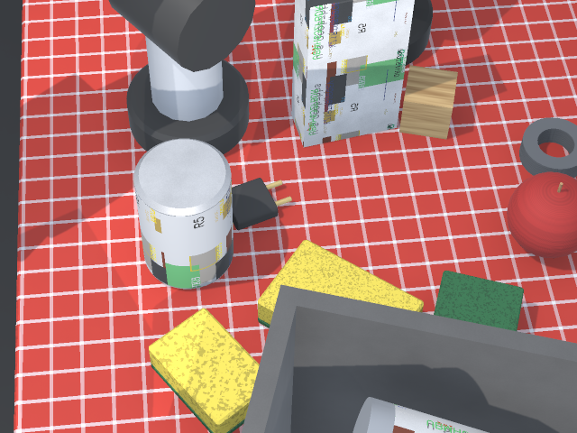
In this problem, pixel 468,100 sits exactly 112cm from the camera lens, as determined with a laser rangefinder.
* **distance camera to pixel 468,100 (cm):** 112
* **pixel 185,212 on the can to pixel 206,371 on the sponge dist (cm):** 12
